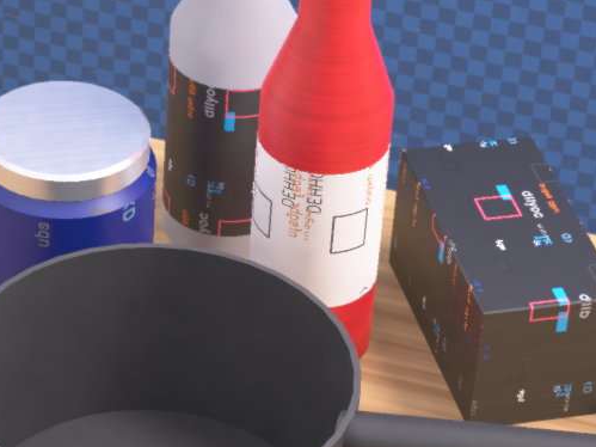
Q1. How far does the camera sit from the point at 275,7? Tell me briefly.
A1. The depth of the point at 275,7 is 1.31 m.

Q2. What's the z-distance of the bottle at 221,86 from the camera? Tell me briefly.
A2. The bottle at 221,86 is at a depth of 1.32 m.

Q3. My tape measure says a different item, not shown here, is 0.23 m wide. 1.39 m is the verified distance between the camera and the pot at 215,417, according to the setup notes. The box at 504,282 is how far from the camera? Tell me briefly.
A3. The camera is separated from the box at 504,282 by 1.38 m.

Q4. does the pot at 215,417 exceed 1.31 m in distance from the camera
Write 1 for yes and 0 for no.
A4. 1

